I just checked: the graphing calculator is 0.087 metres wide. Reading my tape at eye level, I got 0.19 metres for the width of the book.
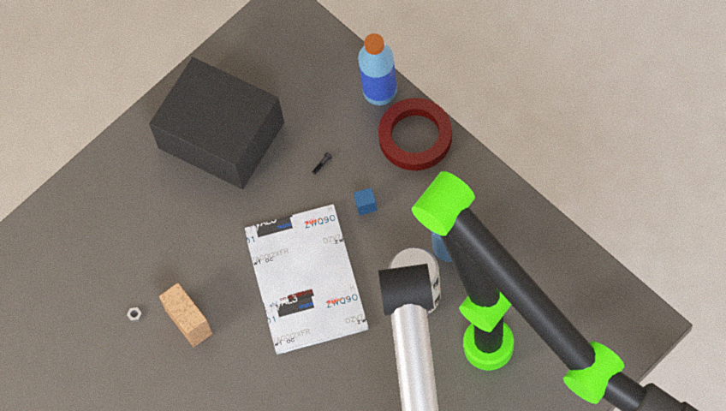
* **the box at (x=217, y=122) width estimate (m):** 0.24
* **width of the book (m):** 0.19
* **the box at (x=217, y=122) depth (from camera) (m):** 3.89
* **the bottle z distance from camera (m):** 3.88
